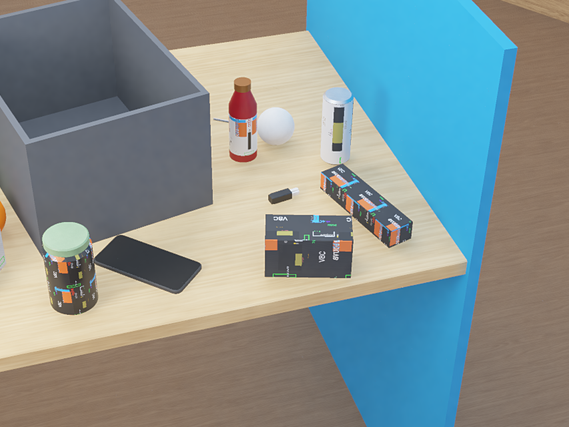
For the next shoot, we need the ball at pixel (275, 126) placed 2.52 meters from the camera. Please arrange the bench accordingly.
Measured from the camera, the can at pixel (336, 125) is 1.89 meters away.
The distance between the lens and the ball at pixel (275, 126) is 1.94 meters.
